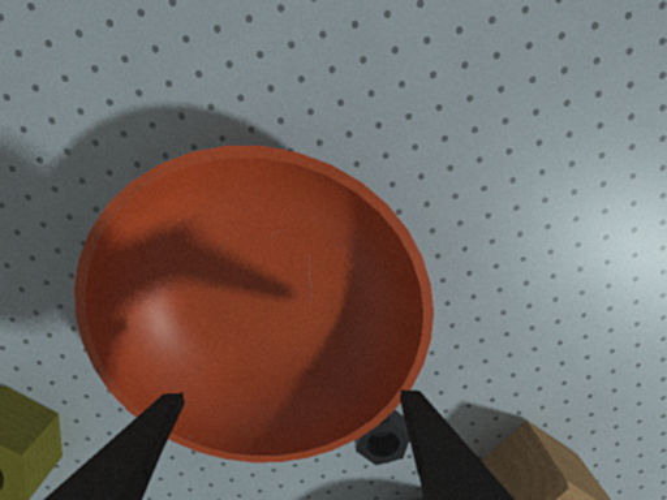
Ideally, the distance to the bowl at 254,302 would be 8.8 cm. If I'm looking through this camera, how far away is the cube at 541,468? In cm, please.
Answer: 14.2 cm
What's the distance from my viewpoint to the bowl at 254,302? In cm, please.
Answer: 13.6 cm
